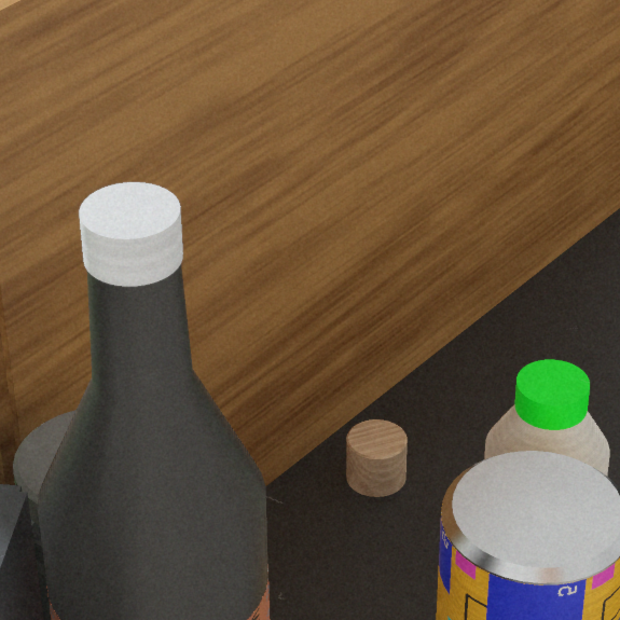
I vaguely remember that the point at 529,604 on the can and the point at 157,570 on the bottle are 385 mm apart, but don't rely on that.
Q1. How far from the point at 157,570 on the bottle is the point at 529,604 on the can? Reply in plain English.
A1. The distance from the point at 529,604 on the can to the point at 157,570 on the bottle is 177 mm.

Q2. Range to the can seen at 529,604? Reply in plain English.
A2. The can seen at 529,604 has a depth from the camera of 732 mm.

